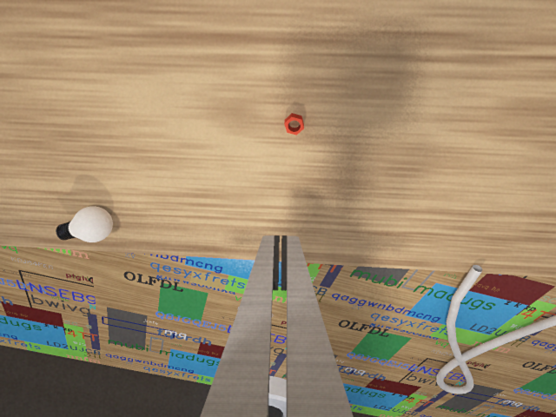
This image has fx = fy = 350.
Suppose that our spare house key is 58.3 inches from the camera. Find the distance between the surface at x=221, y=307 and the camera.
12.6 inches

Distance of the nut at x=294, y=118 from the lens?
7.4 inches

